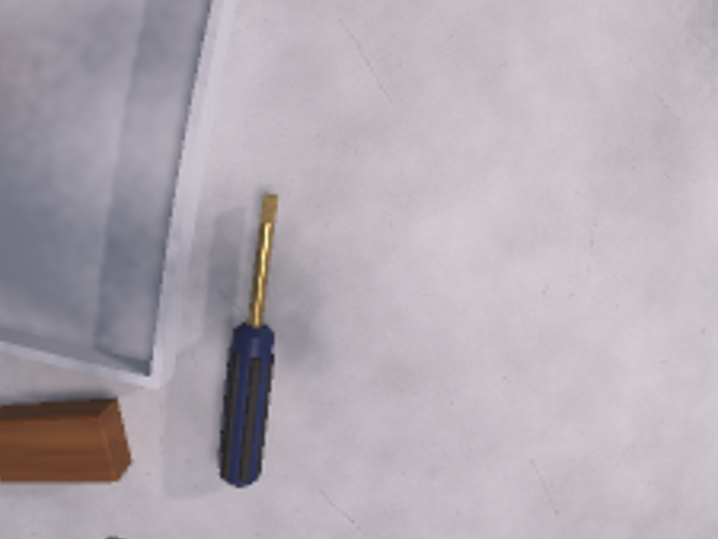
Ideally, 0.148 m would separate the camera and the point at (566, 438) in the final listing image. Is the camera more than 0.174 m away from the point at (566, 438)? yes
